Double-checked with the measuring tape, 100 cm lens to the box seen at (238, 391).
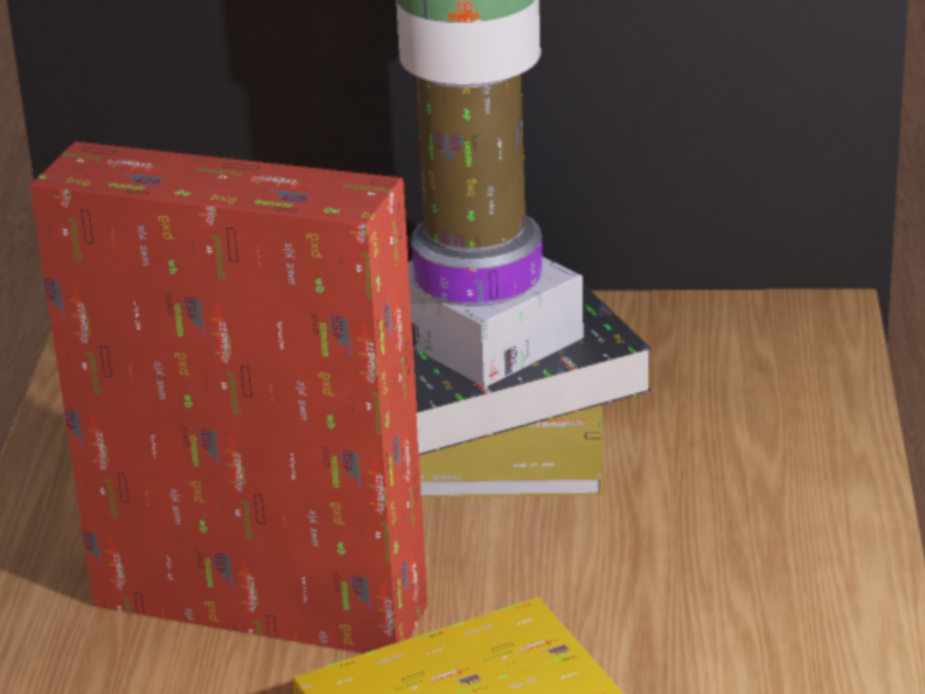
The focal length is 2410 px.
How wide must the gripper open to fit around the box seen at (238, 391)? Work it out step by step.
Distance = 100.0 cm, as given
Edges: (63, 406), (414, 385)
Span in pixels = √((414 − 63)² + (406 − 385)²) = 352 px
Actual span = distance × span in pixels ÷ focal length = 100.0 × 352 ÷ 2410 = 14.6 cm
